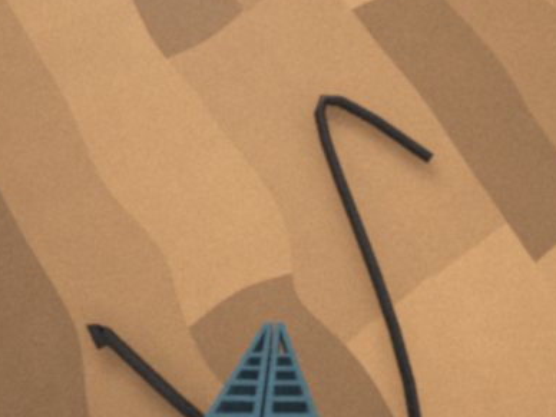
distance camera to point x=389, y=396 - 19.2 centimetres
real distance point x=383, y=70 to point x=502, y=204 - 8.2 centimetres
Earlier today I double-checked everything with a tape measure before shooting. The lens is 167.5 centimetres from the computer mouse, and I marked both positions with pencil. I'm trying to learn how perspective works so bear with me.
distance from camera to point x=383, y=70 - 22.7 centimetres
